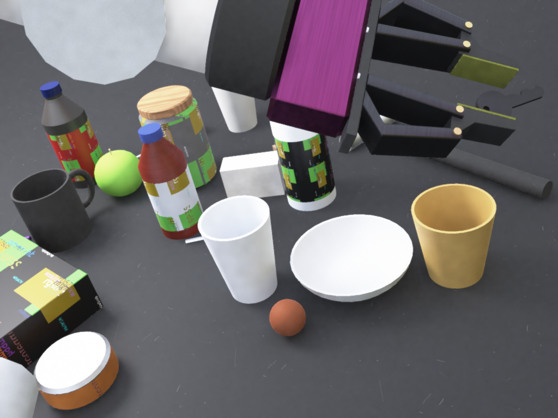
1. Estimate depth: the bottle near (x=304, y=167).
81.9 cm.
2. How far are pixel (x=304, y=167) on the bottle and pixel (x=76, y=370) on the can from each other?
37.3 cm.
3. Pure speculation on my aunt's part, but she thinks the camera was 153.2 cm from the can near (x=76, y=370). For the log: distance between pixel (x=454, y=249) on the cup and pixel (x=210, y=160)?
44.2 cm.
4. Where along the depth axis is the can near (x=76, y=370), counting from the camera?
65.5 cm.
